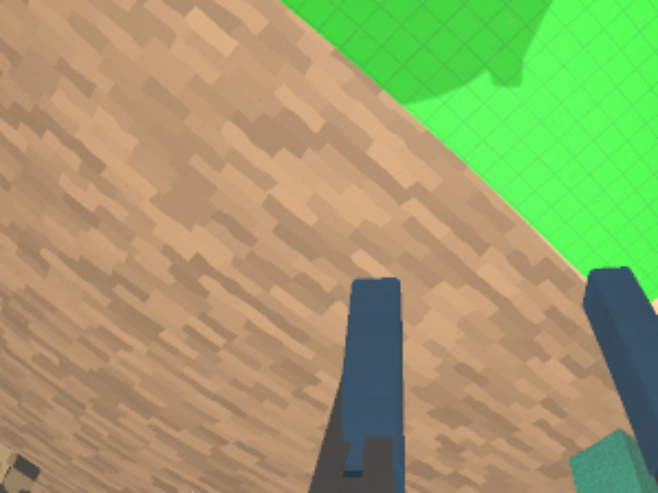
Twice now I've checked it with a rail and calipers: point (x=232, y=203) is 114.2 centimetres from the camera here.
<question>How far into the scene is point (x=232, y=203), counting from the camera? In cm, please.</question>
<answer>114.2</answer>
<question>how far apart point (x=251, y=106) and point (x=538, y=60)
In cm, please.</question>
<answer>93.3</answer>
